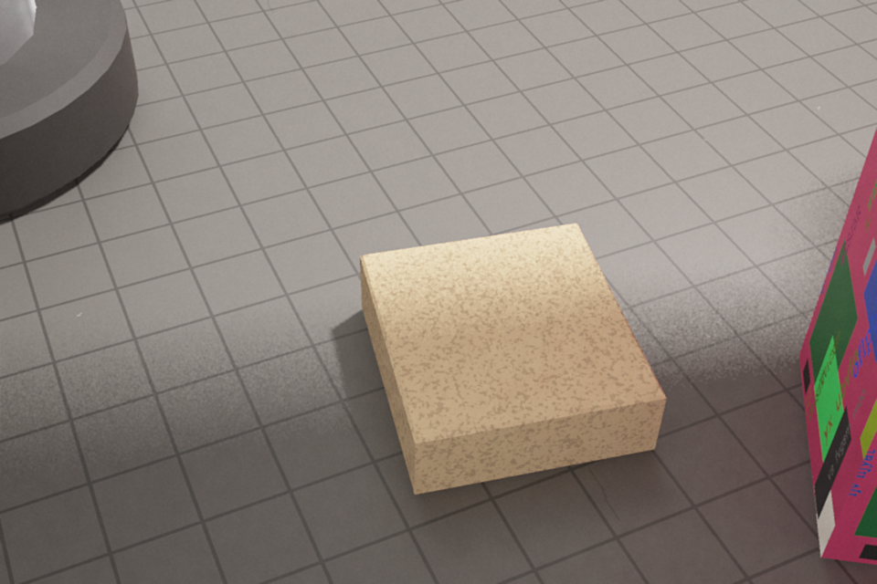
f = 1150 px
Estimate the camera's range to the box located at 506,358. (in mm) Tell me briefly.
Estimated at 303 millimeters.

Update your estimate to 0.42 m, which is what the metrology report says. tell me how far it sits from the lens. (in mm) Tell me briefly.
The answer is 420 millimeters.

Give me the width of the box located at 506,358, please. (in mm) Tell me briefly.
95 millimeters

